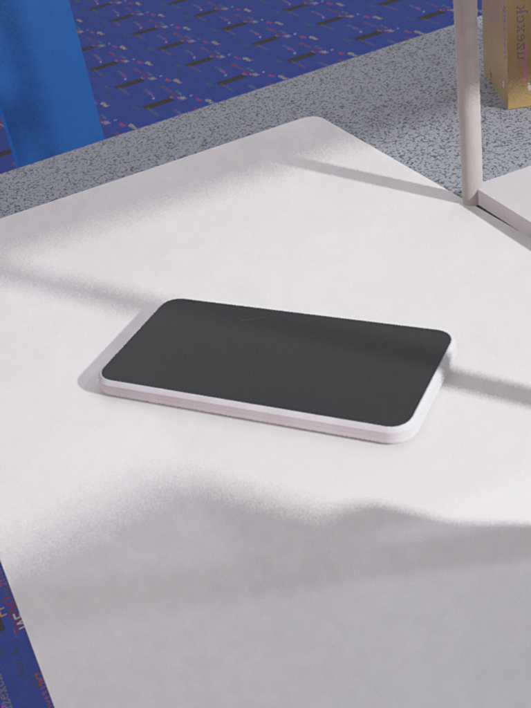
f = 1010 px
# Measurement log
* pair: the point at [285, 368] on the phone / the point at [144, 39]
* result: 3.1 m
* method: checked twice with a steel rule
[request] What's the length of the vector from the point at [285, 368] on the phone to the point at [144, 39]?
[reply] 3.1 m
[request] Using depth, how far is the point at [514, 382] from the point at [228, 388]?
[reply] approximately 0.124 m
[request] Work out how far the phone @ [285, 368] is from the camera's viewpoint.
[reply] approximately 0.452 m
